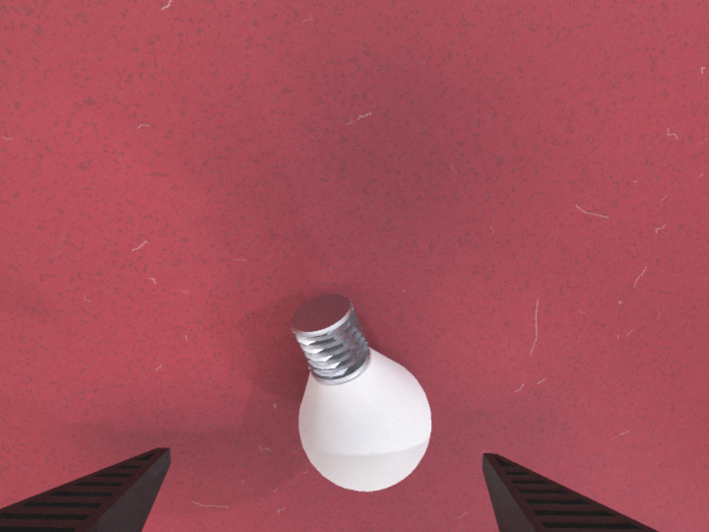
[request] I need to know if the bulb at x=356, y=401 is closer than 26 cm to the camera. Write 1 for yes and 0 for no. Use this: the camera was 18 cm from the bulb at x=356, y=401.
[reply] 1
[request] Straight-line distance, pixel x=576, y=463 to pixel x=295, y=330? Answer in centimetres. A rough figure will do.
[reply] 16
